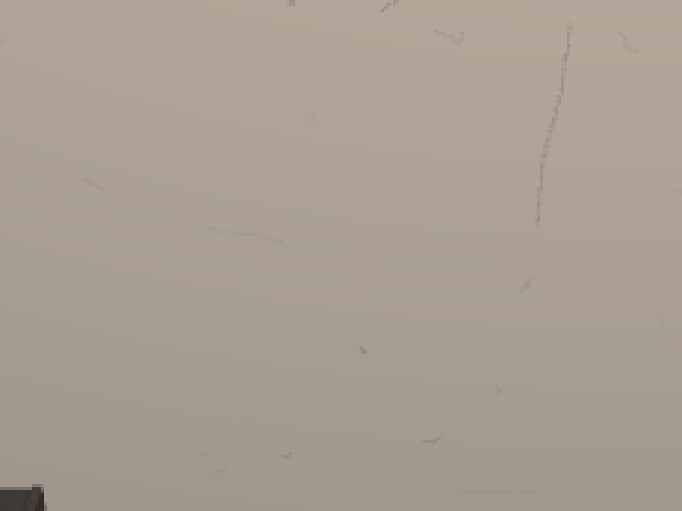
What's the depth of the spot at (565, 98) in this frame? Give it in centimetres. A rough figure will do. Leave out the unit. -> 20
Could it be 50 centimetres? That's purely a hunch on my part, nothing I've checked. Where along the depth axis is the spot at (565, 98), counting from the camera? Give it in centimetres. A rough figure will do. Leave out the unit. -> 20
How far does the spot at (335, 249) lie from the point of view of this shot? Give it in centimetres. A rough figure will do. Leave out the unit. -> 21
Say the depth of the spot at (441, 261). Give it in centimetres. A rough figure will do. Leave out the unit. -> 22
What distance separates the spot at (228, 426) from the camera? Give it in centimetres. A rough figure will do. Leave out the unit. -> 23
